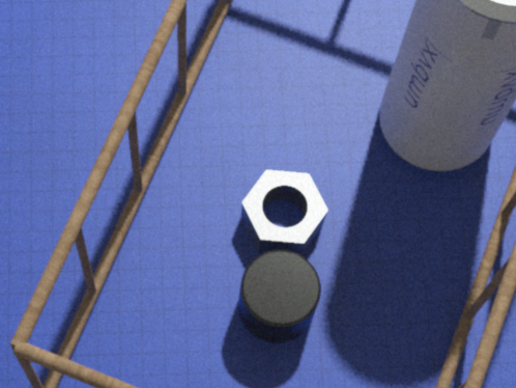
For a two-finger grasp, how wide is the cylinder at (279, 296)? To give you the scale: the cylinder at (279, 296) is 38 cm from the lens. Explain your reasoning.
Distance ≈ 38.0 cm, as given
Opposite edges: (240, 289), (317, 304)
Size in the image = √((317 - 240)² + (304 - 289)²) = 78 px
Focal length ≈ 1160 px
Actual size = distance × size in the image / focal length = 38.0 × 78 / 1160 = 2.6 cm
